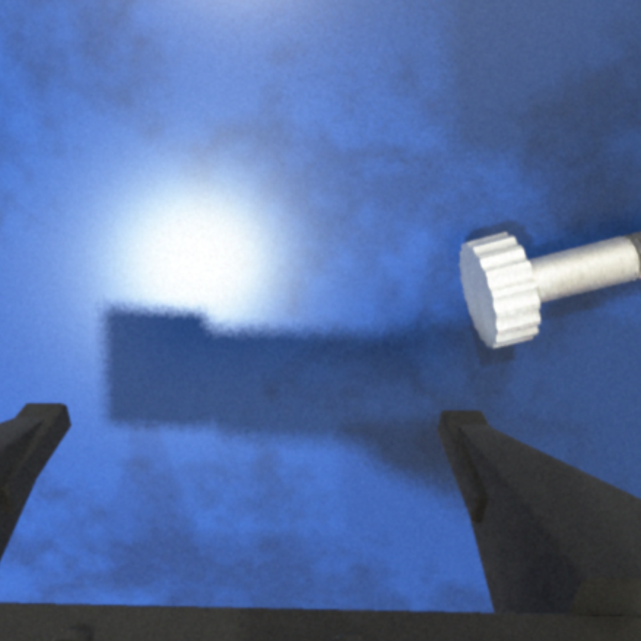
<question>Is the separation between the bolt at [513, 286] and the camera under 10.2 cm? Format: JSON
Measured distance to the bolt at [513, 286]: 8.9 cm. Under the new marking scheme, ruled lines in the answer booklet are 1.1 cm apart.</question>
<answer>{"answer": true}</answer>
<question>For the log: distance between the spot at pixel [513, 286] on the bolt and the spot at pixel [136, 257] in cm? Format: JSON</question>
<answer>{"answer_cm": 8}</answer>
